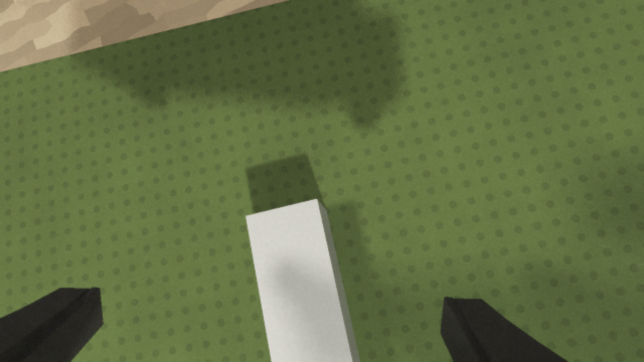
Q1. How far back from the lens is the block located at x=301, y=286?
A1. It's about 17.4 cm away.

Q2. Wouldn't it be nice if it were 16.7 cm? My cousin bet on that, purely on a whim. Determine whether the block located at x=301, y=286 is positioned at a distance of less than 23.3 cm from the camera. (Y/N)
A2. Y.

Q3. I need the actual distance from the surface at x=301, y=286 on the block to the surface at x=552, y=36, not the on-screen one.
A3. Looks like 16.9 cm.

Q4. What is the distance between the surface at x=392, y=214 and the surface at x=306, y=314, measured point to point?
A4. roughly 6.4 cm

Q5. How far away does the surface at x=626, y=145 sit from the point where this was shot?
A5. Maybe 19.8 cm.

